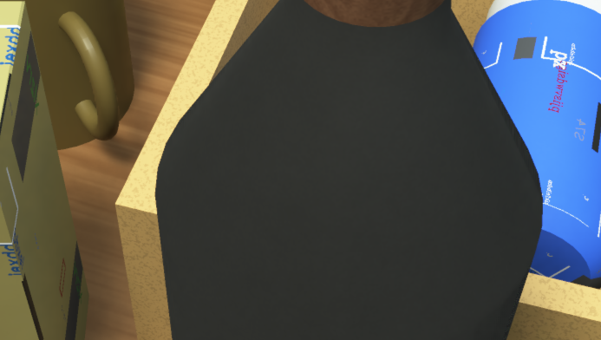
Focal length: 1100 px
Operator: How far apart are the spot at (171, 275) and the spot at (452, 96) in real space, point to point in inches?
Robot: I get 3 in.
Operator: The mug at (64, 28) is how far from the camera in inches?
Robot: 19.3 in from the camera.
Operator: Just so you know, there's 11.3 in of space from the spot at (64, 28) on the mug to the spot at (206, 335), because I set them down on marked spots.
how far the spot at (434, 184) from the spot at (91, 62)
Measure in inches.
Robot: 12.1 in
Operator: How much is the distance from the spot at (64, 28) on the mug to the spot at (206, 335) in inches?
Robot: According to the information above, 11.3 in.
